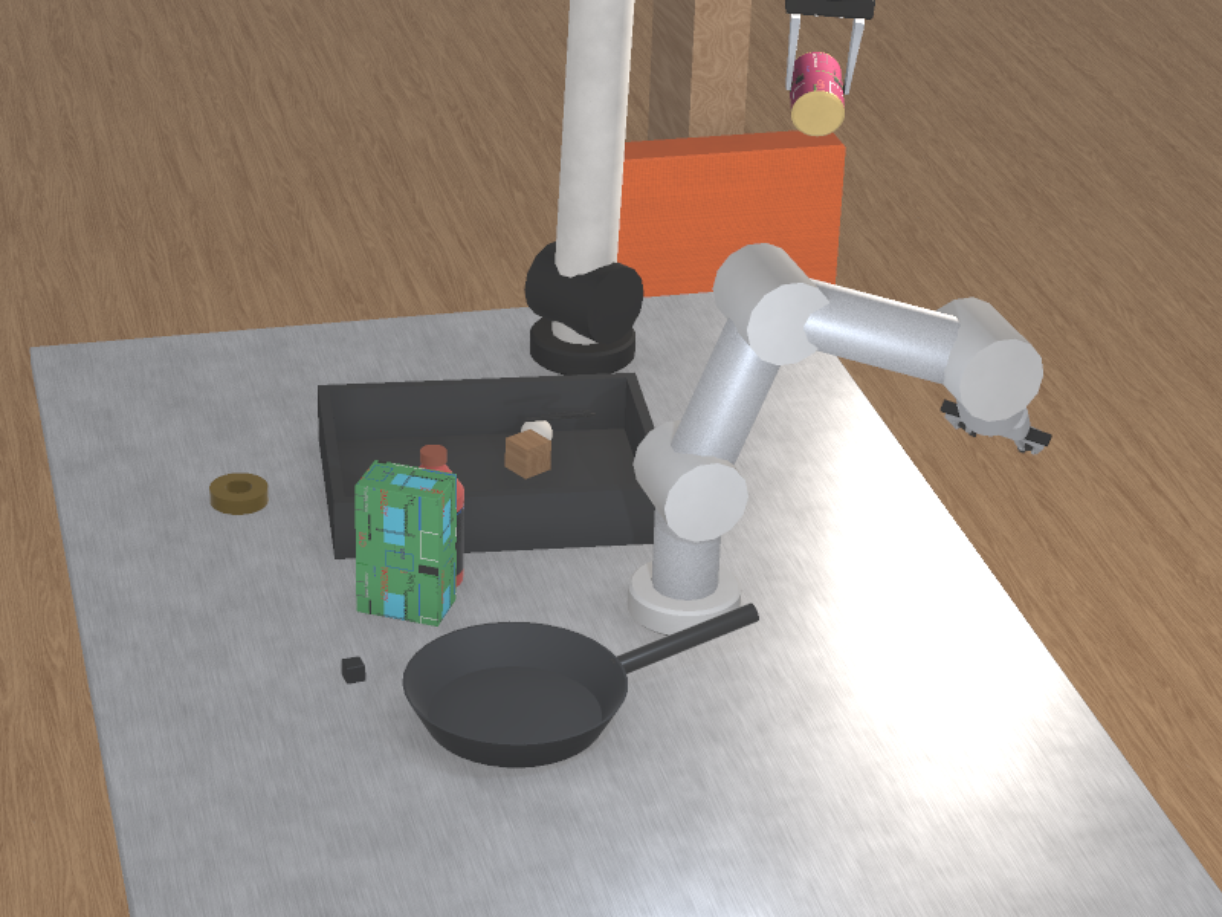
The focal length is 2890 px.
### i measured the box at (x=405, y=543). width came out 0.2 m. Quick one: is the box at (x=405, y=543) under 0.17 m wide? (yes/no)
no

